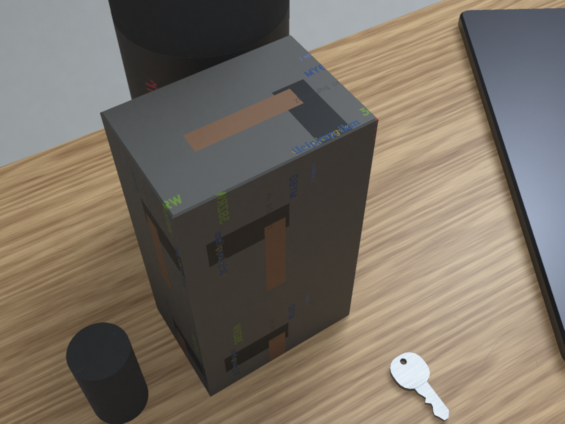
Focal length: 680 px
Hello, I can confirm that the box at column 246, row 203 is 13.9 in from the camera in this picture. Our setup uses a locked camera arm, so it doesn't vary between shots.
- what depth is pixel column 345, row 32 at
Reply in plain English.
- The scene depth at pixel column 345, row 32 is 103 in.
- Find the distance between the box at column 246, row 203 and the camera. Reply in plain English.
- The box at column 246, row 203 has a depth from the camera of 13.9 in.
